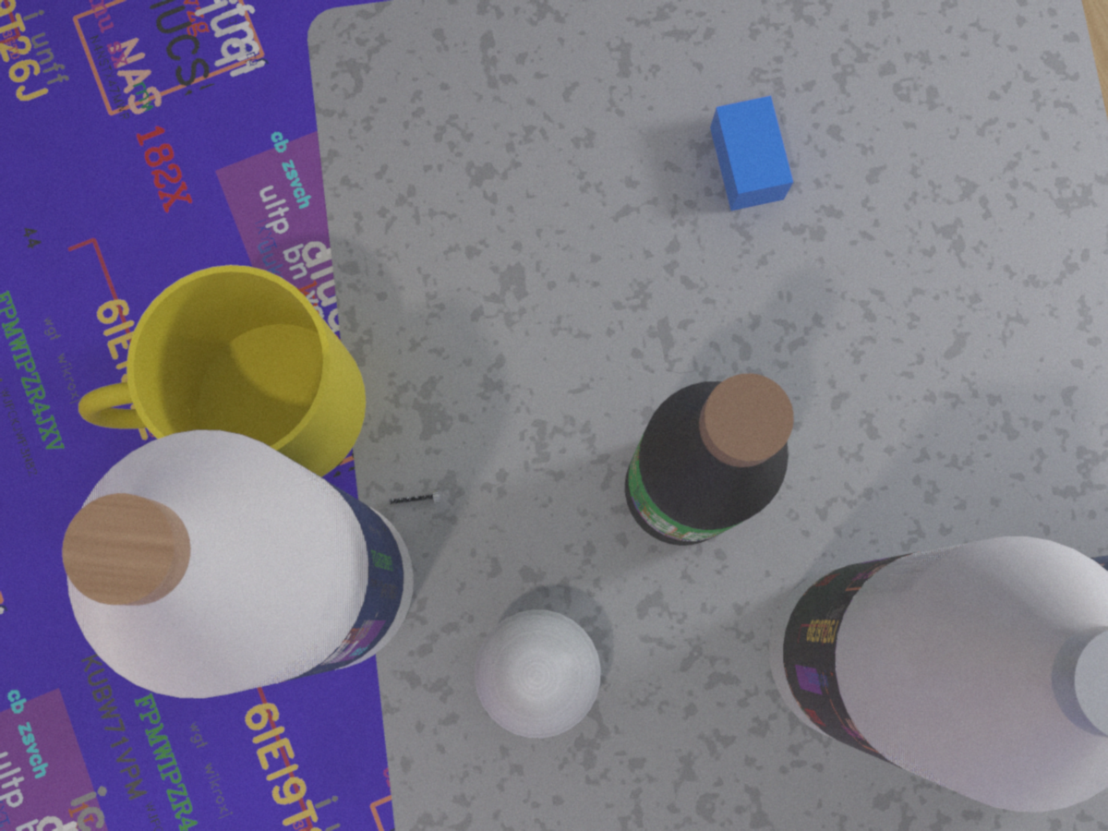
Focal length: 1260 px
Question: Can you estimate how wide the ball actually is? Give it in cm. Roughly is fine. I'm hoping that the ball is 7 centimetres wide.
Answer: The ball measures 6 centimetres across.

